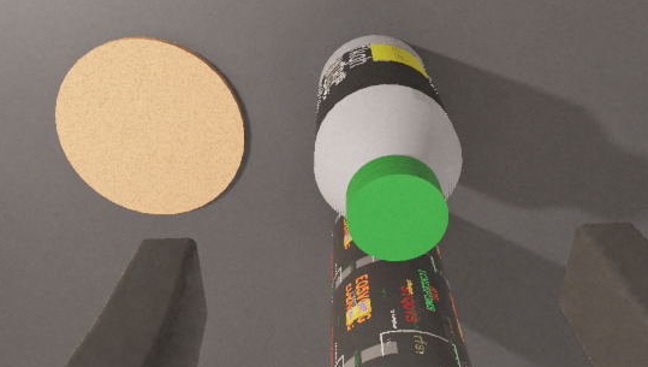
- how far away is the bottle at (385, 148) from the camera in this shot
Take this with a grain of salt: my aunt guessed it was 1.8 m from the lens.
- ~0.183 m.
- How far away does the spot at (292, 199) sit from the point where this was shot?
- ~0.307 m.
